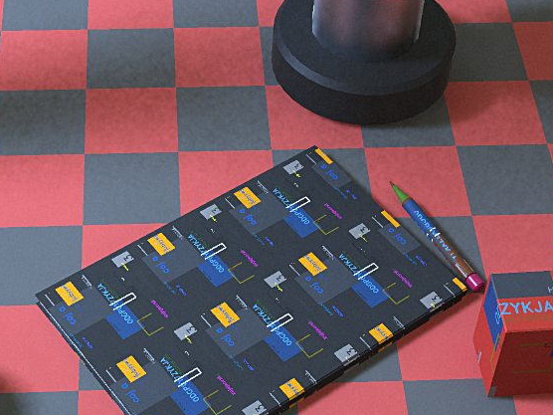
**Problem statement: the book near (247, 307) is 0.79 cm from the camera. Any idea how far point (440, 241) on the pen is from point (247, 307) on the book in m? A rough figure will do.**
0.13m

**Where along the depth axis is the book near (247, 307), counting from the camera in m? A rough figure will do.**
Roughly 0.79m. The 0.79 cm figure must have the wrong number or unit.

